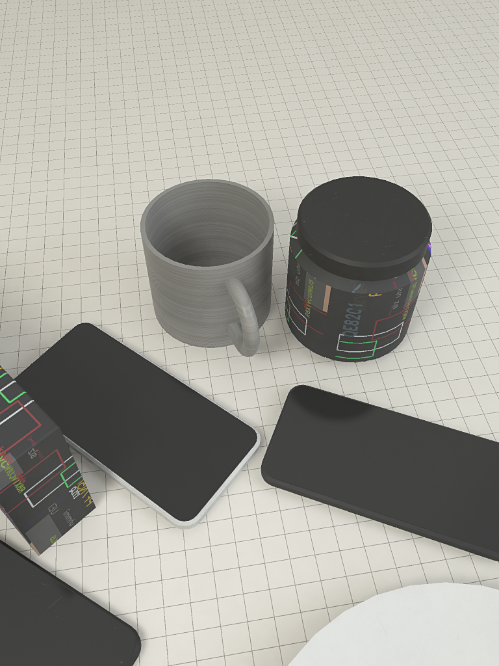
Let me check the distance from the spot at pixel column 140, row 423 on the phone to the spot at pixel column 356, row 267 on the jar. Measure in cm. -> 16cm
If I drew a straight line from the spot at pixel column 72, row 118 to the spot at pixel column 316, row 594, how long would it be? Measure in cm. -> 47.7cm
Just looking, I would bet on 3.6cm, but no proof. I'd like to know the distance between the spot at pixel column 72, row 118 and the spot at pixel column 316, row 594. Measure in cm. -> 47.7cm
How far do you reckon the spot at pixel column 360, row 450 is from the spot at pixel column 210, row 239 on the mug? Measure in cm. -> 19cm
